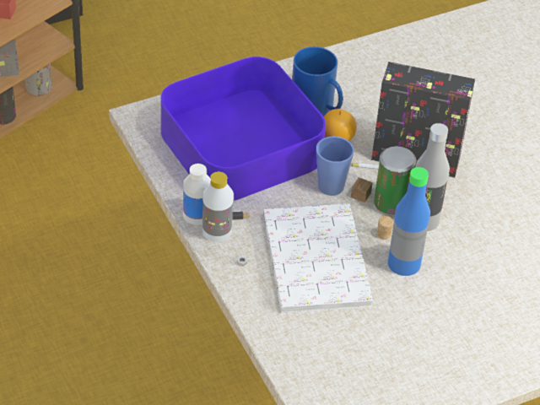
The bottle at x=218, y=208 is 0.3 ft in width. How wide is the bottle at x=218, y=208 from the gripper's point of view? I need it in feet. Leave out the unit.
0.3
